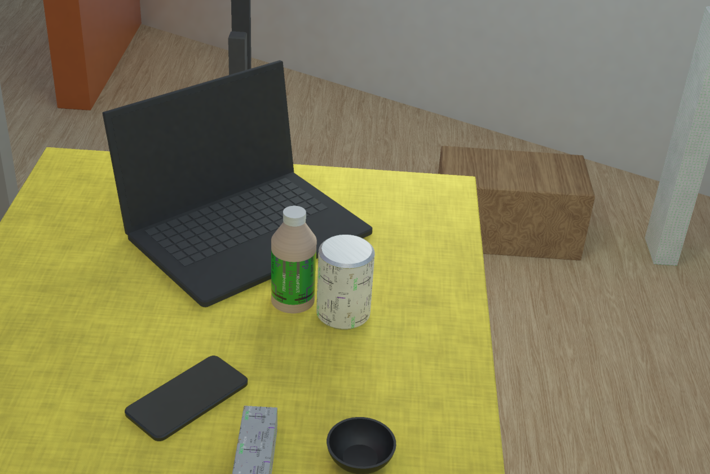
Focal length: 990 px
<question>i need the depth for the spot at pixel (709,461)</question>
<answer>2397 millimeters.</answer>
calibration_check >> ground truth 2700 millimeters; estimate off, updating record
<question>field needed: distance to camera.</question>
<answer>2700 millimeters.</answer>
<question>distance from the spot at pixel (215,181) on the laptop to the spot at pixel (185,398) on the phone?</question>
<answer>502 millimeters.</answer>
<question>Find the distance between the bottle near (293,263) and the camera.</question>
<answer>1478 millimeters.</answer>
